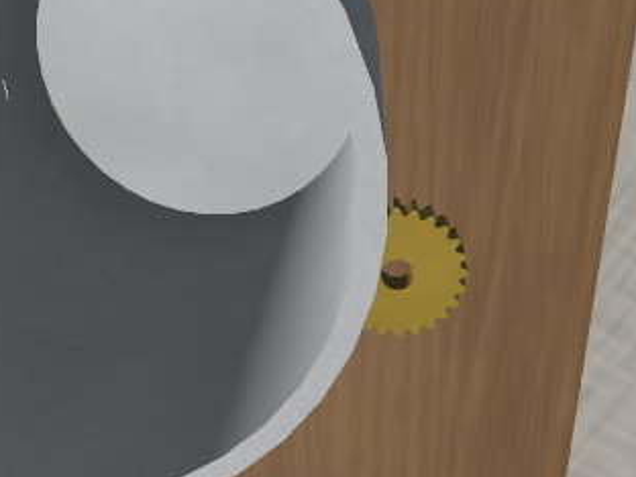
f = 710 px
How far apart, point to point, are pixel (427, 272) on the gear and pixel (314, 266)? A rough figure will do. 0.07 m.
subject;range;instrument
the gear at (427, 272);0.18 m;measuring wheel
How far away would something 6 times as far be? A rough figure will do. 1.08 m.
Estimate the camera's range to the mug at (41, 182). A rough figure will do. 0.16 m.
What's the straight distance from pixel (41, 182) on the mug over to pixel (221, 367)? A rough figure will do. 0.07 m.
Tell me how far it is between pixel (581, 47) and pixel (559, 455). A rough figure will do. 0.12 m.
